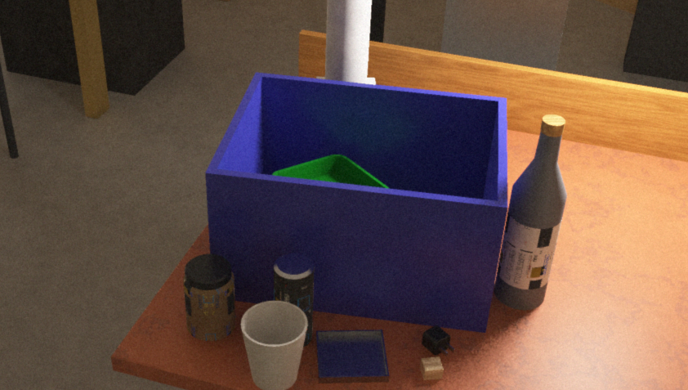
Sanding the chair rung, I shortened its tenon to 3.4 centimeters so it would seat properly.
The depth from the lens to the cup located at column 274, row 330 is 118.5 centimeters.
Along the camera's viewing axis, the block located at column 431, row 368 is 118.4 centimeters out.
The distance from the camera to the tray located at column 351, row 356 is 121.6 centimeters.
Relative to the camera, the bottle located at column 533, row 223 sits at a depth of 122.5 centimeters.
